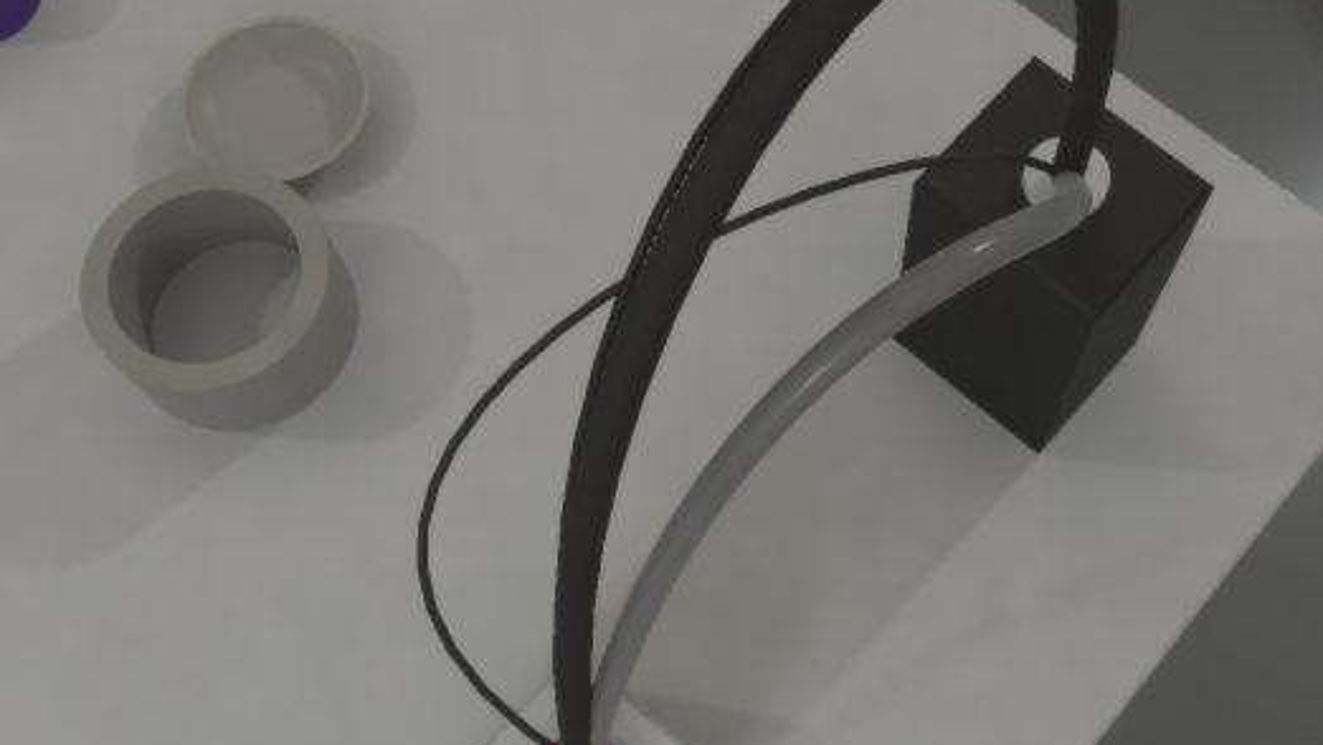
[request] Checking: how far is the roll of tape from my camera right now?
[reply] Approximately 69.3 centimeters.
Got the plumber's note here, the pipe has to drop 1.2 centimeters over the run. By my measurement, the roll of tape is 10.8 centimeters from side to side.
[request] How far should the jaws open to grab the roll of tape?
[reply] 10.8 centimeters, as you mentioned.
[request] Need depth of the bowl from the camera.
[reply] 73.6 centimeters.
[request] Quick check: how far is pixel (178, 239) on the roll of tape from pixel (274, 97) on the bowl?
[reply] Straight line: 8.3 centimeters.
